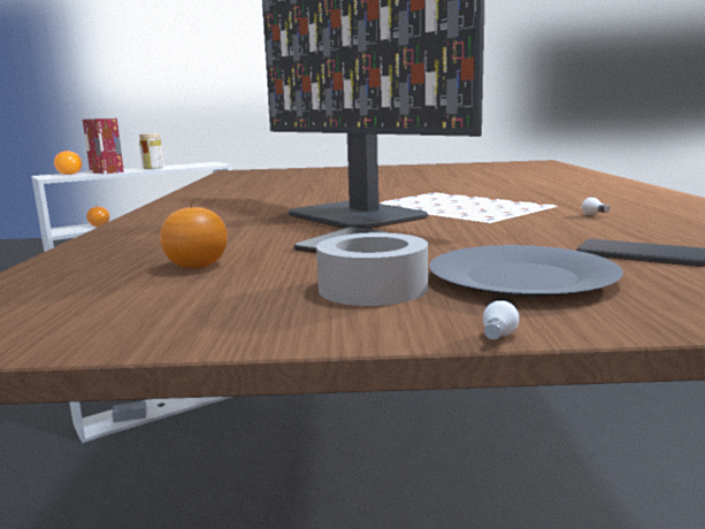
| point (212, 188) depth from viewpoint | 152.7 centimeters |
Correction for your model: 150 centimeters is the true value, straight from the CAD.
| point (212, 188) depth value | 150 centimeters |
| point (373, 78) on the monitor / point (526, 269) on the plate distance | 43.7 centimeters |
